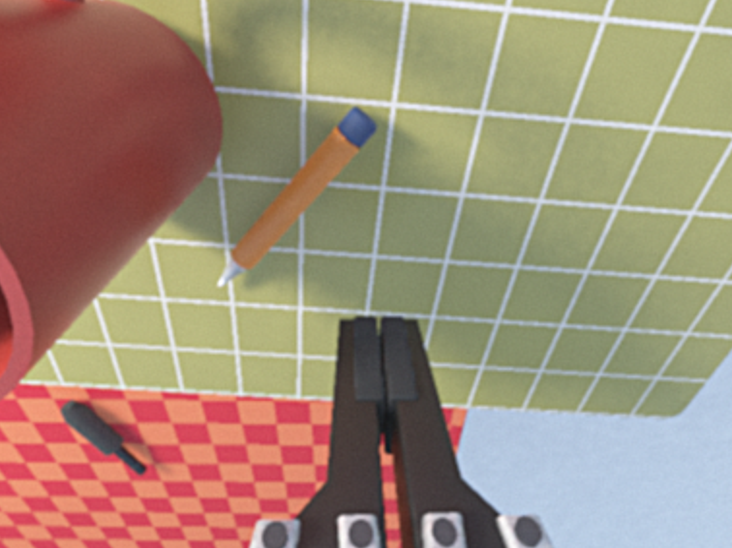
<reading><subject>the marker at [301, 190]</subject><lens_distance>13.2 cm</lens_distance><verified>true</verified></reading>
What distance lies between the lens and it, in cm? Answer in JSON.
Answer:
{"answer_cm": 13.2}
